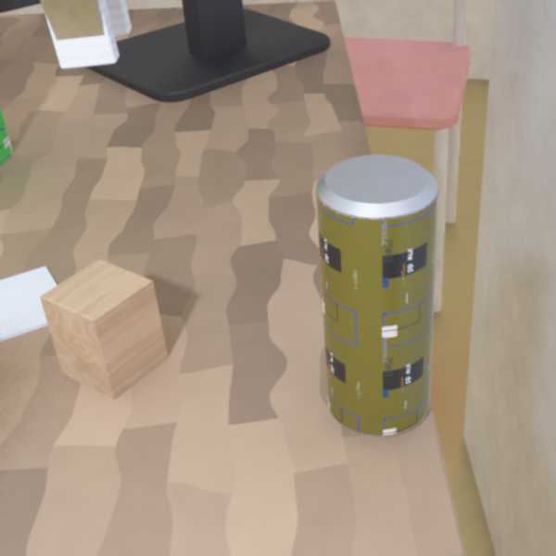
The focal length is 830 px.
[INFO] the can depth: 359 mm
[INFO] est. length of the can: 138 mm
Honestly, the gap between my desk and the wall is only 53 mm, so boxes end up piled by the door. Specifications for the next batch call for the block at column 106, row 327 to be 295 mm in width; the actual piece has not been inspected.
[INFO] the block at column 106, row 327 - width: 57 mm
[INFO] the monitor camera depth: 829 mm
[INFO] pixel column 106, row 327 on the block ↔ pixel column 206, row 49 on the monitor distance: 484 mm
